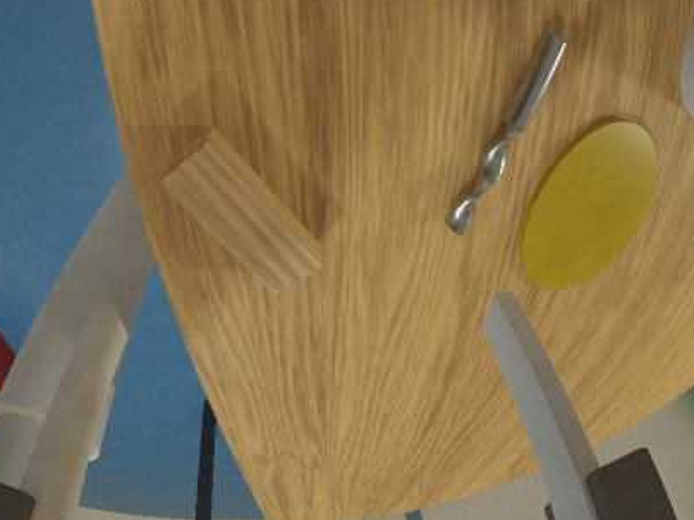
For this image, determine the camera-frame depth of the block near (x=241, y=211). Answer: About 12.5 cm.
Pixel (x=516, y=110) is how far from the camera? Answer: About 13 cm.
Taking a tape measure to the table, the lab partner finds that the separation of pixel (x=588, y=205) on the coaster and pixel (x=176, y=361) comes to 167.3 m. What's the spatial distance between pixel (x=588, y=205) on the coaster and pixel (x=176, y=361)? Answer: Roughly 167.3 cm. The 167.3 m figure must have the wrong number or unit.
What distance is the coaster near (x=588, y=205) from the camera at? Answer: About 17.4 cm.
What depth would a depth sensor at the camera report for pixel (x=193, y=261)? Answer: About 15.4 cm.
